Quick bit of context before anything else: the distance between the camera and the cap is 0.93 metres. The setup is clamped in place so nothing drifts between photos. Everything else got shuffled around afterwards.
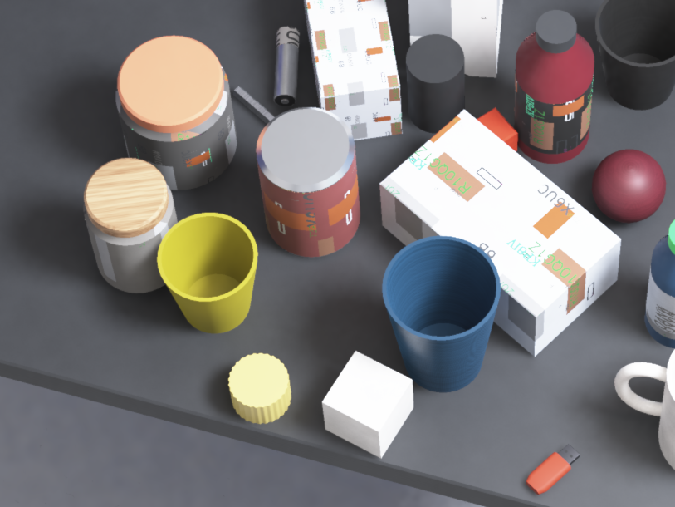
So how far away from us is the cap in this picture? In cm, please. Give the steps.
Distance ≈ 93.0 cm (your figure)
There's nothing to calculate: the depth is 93.0 cm.
